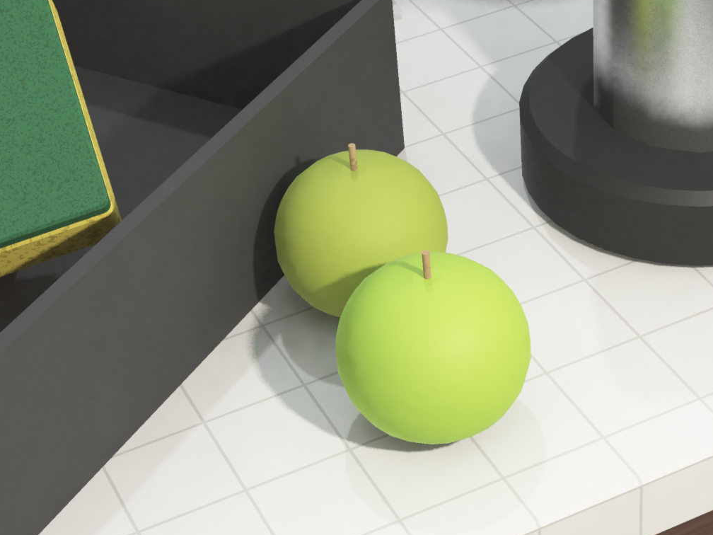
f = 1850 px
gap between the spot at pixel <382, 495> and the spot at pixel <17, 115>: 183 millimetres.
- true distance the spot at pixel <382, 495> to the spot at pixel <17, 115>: 183 millimetres
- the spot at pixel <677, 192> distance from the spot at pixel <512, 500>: 139 millimetres
